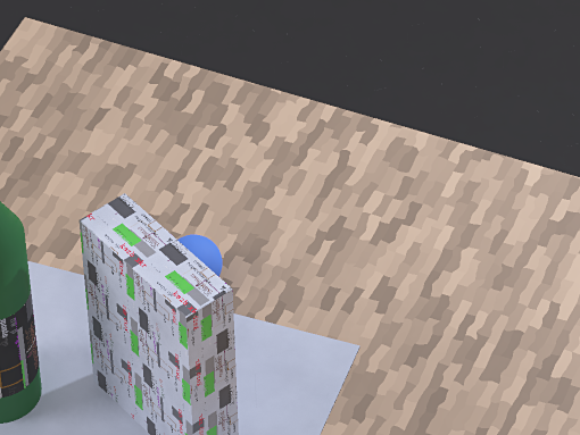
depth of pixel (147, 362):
3.14m
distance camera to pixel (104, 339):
3.2m
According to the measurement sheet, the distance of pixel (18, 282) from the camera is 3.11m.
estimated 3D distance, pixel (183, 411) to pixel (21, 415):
0.2m
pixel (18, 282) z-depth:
3.11m
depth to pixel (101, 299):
3.15m
